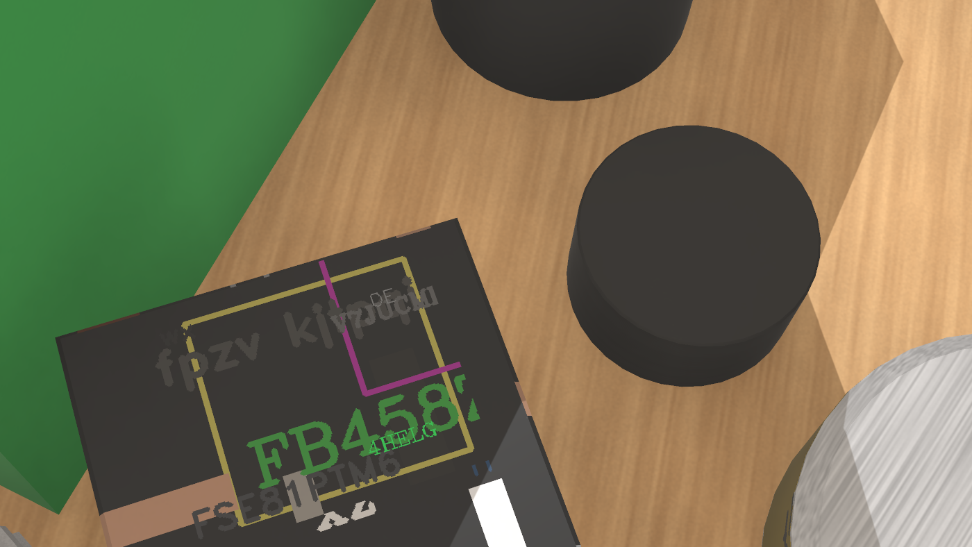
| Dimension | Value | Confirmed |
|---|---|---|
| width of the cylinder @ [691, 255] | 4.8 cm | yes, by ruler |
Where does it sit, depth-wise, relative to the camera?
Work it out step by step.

Actual size = 4.8 cm (your figure)
Edges: (580, 201), (797, 309)
Size in the image = √((797 - 580)² + (309 - 201)²) = 242 px
Focal length ≈ 1460 px
Distance from the camera = focal length × actual size / size in the image = 1460 × 4.8 / 242 = 29.0 cm
